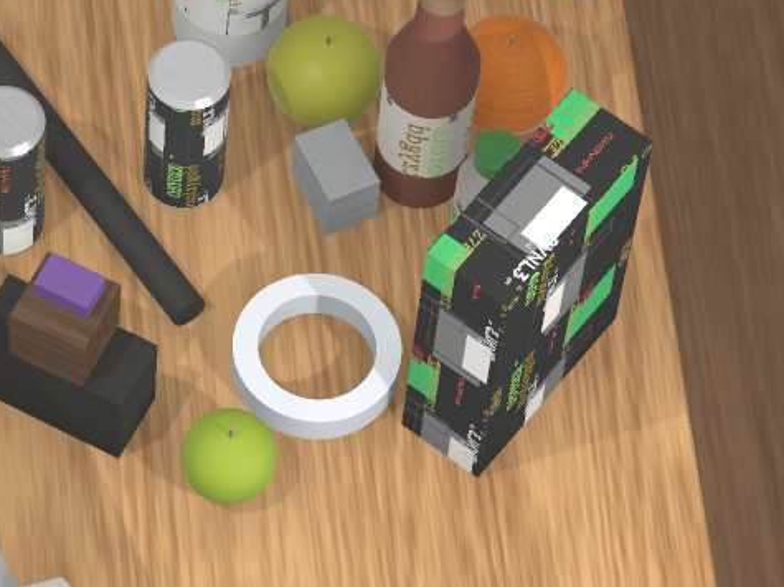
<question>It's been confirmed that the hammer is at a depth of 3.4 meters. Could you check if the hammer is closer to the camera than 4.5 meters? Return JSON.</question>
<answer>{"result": true}</answer>
